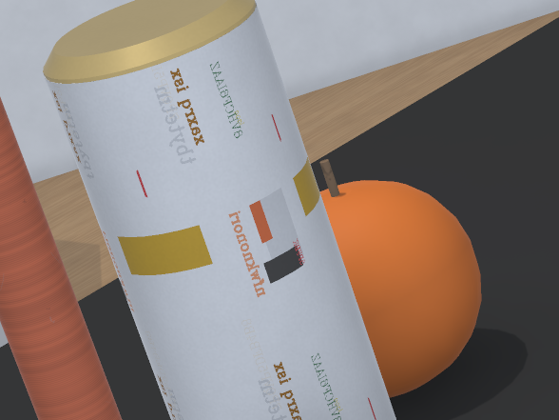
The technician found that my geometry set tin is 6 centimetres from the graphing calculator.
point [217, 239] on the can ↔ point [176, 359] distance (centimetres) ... 3
